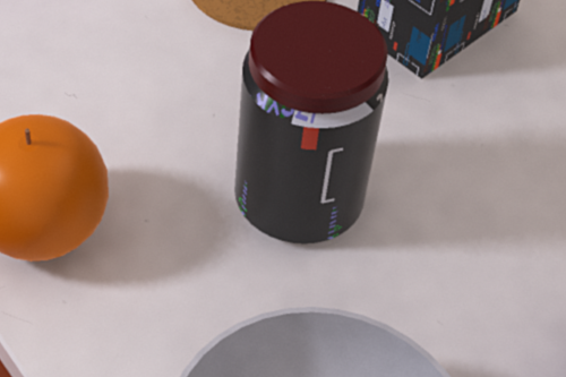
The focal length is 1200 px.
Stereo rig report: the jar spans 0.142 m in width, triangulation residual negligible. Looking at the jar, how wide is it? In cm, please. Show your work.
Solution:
Real span ≈ 14.2 cm, as given
Answer: 14.2 cm
